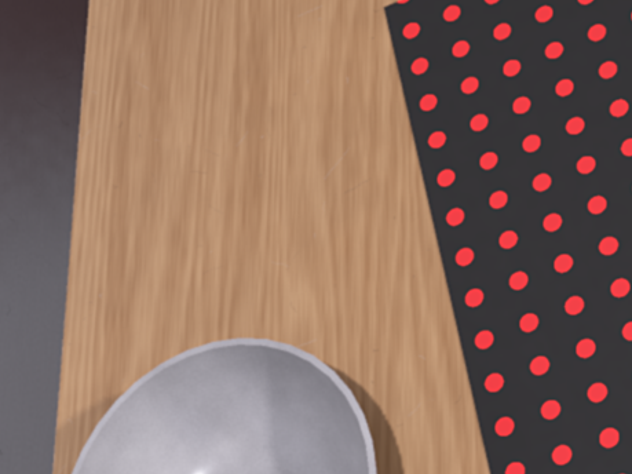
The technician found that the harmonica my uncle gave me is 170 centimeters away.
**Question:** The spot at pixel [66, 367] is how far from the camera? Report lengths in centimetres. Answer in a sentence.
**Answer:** The distance from the camera to the spot at pixel [66, 367] is 102.1 centimeters.

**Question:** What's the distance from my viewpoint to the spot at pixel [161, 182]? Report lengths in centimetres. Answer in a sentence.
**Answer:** The range from the camera to the spot at pixel [161, 182] is 104.4 centimeters.

